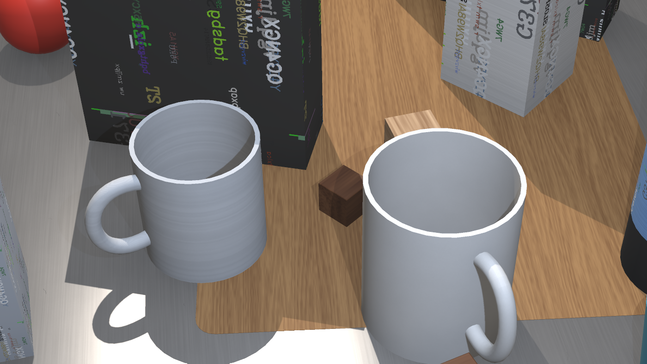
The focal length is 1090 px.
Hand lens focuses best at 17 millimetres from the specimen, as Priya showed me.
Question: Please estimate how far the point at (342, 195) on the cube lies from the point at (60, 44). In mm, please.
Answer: 290 millimetres.

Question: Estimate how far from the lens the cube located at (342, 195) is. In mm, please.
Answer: 711 millimetres.

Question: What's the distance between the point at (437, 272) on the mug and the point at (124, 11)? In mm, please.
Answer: 278 millimetres.

